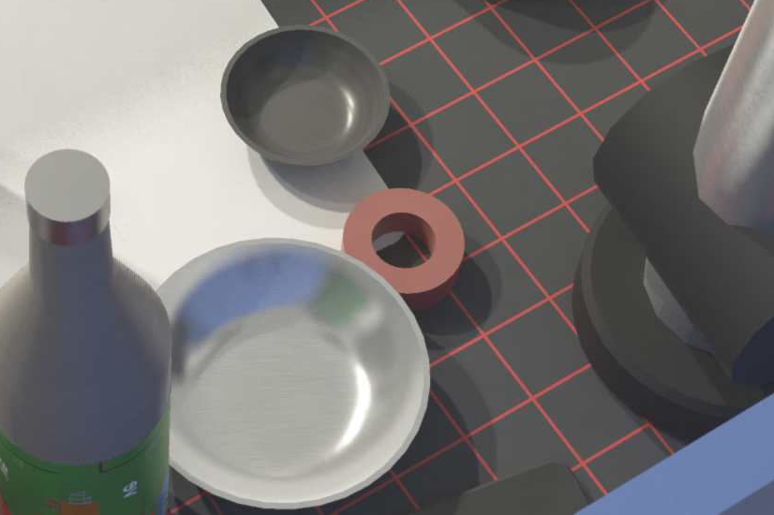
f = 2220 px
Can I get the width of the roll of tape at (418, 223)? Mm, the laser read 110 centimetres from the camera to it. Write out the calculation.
Distance from the camera = 110.0 cm (as stated)
Opposite edges: (362, 201), (456, 281)
Apparent span = √((456 − 362)² + (281 − 201)²) = 123 px
True span = distance from the camera × apparent span ÷ focal length = 110.0 × 123 ÷ 2220 = 6.1 cm
